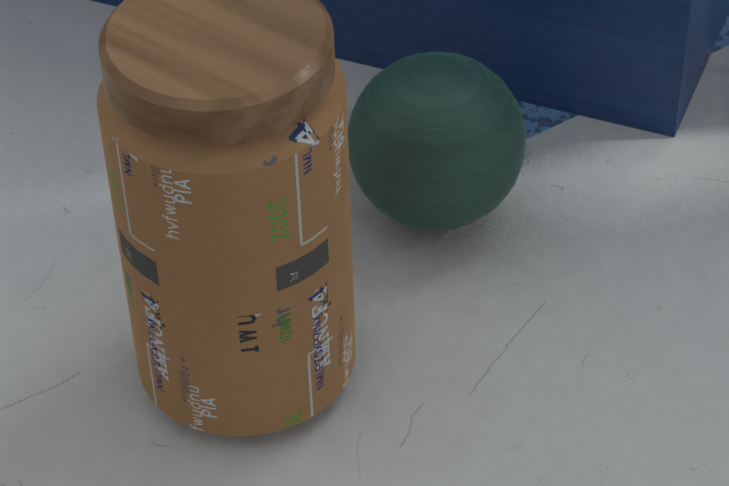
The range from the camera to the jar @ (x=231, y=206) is 462 mm.
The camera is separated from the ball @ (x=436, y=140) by 552 mm.
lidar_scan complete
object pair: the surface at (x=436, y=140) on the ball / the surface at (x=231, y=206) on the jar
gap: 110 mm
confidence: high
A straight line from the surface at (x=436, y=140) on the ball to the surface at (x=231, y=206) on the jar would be 110 mm long.
